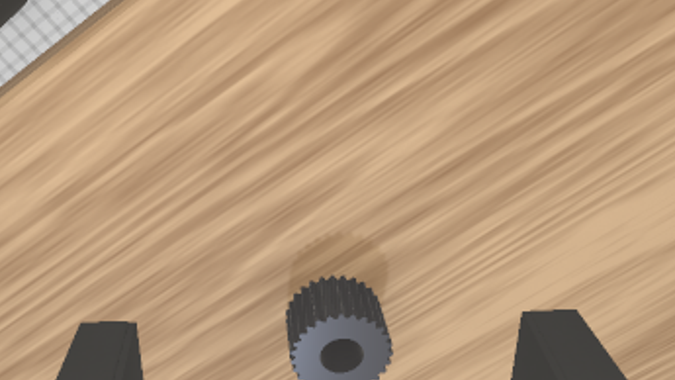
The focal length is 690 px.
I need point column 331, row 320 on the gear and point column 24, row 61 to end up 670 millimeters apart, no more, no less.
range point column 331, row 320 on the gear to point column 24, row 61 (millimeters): 909
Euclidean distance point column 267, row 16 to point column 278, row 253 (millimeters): 73
